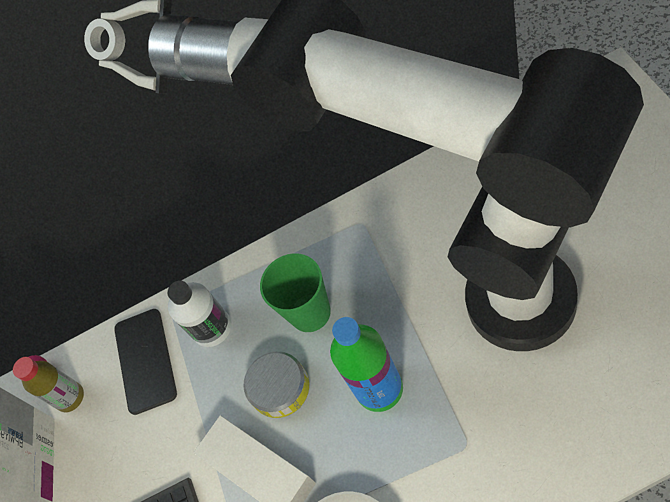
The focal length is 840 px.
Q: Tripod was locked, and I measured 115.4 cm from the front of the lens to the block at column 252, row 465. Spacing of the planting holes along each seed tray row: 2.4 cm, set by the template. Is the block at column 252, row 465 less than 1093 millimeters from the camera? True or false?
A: False
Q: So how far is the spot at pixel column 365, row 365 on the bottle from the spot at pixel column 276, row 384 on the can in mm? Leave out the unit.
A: 203
